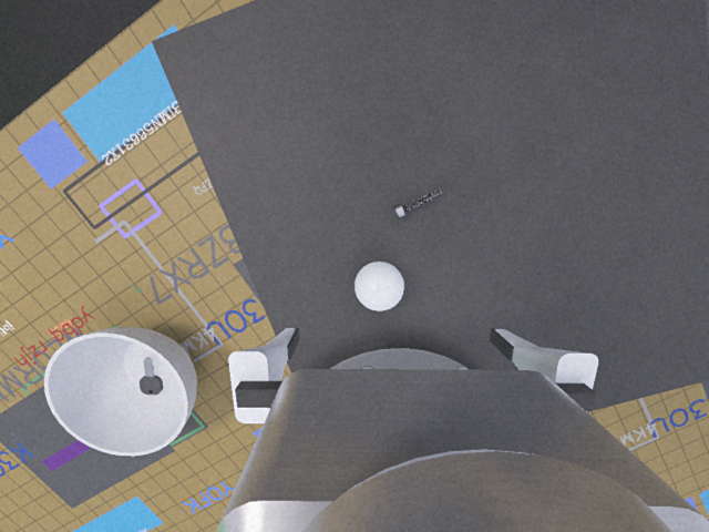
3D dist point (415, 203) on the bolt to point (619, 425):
31.2 centimeters
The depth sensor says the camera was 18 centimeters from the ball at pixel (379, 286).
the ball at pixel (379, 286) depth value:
18 centimeters
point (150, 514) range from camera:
27.1 centimeters
